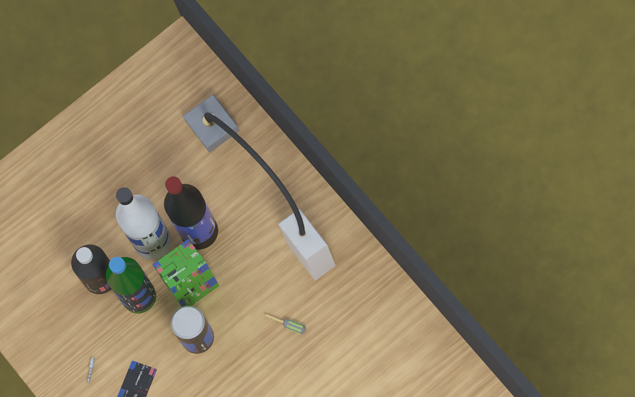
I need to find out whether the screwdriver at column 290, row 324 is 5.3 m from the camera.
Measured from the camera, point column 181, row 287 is 4.88 m away.
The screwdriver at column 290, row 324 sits 4.95 m from the camera.
